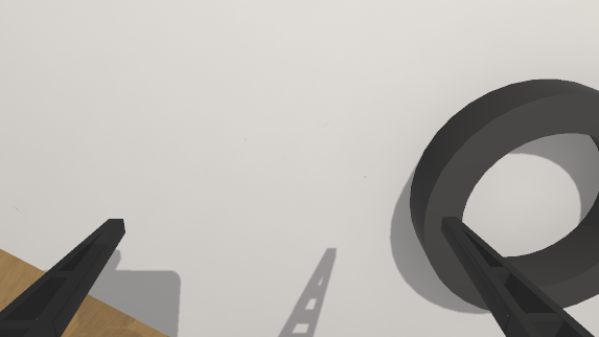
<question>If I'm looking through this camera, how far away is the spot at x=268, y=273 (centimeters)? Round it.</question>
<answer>23</answer>
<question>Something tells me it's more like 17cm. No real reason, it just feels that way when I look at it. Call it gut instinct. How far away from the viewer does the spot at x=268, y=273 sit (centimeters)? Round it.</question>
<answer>23</answer>
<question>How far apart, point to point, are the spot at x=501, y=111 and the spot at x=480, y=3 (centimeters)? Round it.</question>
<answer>4</answer>
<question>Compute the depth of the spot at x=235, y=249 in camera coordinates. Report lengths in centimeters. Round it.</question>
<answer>22</answer>
